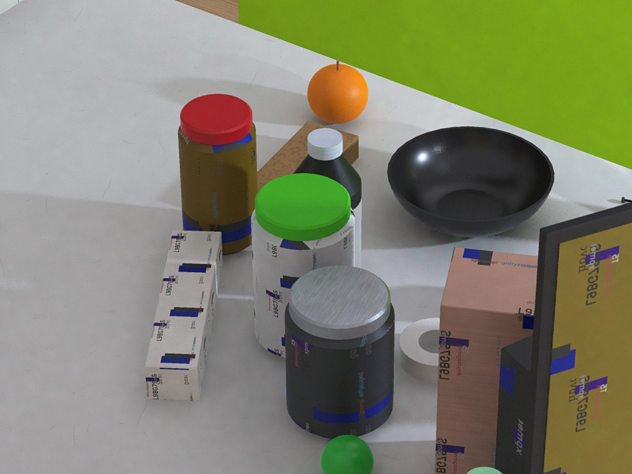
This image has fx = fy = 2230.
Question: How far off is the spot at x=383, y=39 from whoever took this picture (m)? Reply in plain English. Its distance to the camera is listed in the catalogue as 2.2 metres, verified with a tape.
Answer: That's 2.2 metres.

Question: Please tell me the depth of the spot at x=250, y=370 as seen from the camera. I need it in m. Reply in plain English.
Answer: That's 1.56 metres.

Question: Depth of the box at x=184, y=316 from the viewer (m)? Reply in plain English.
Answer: 1.56 metres.

